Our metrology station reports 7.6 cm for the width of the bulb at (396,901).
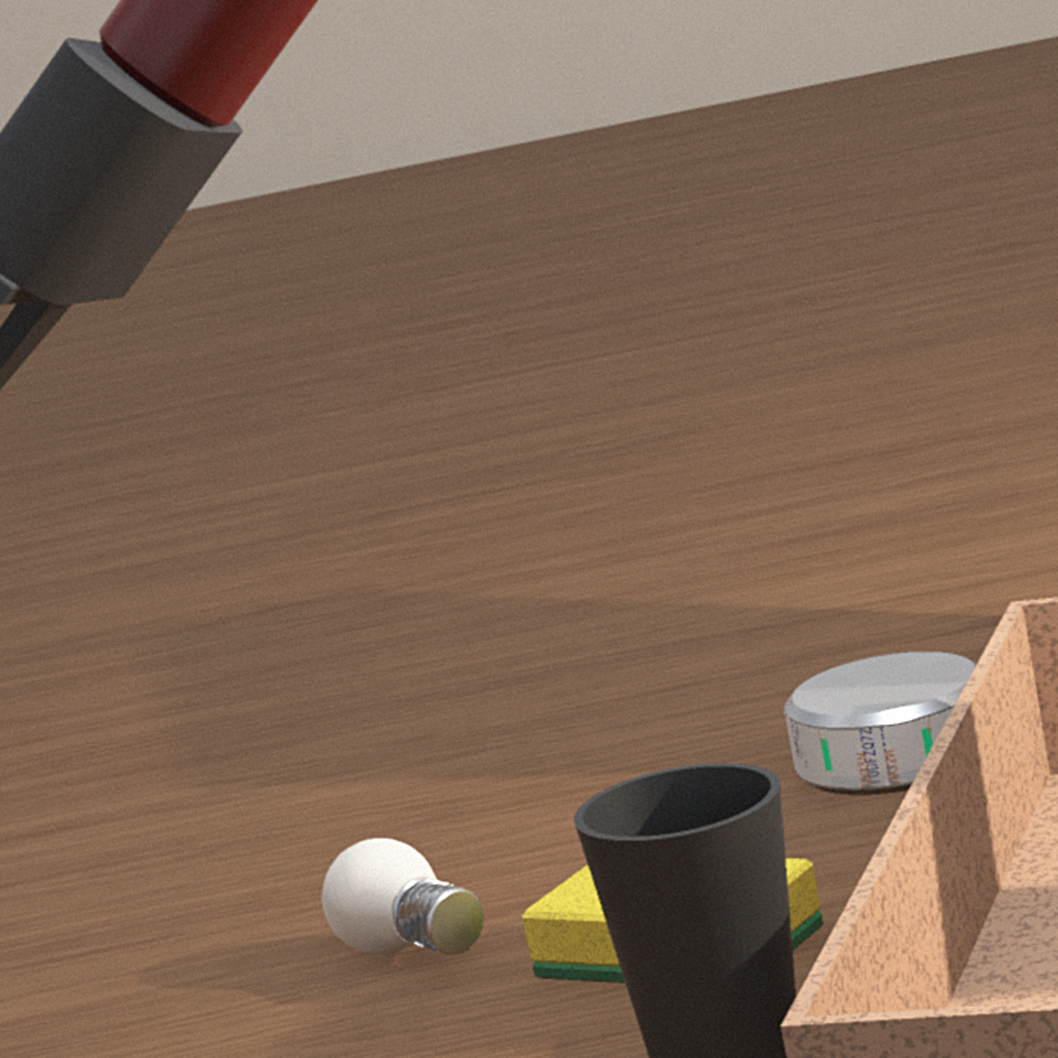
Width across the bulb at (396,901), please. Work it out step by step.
Actual size = 7.6 cm (as stated)
No estimate is needed, so the answer is 7.6 cm.
